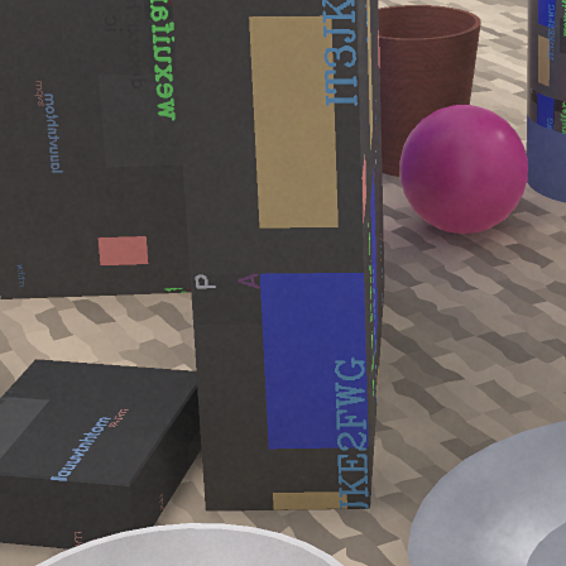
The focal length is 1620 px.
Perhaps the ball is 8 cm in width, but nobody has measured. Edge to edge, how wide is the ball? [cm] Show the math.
Distance ≈ 82.5 cm
Edge pixels: (399, 169), (527, 169)
Apparent size = 527 - 399 = 128 px
Physical size = distance * apparent size / focal length = 82.5 * 128 / 1620 = 6.5 cm
